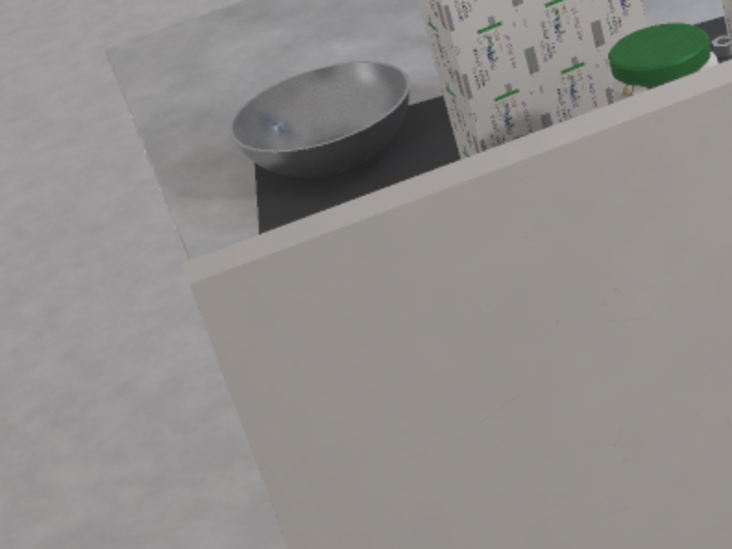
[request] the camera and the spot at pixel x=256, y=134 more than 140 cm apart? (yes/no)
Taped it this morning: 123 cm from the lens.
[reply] No.
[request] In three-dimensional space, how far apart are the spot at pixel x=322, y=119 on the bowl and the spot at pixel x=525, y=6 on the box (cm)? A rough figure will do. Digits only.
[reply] 25
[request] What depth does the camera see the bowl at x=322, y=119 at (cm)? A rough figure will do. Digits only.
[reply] 125
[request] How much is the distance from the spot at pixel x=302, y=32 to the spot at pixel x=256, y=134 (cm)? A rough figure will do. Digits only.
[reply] 23
